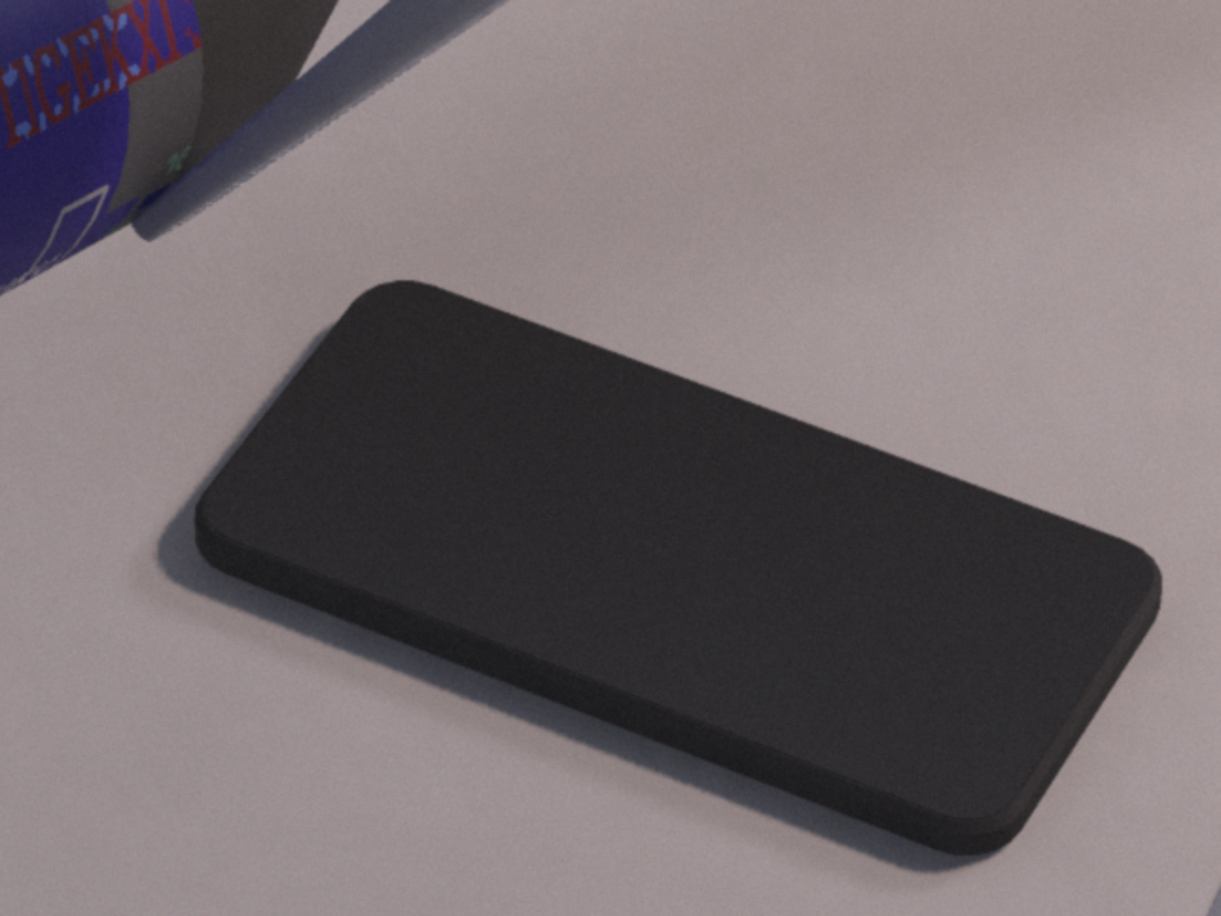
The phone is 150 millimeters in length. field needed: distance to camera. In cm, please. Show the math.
Actual span = 15.0 cm, as given
Opposite edges: (275, 401), (1092, 718)
Apparent span = sqrt((1092 - 275)^2 + (718 - 401)^2) = 876 px
Focal length: about 6770 px
Depth = focal length * actual span / apparent span = 6770 * 15.0 / 876 = 115.9 cm
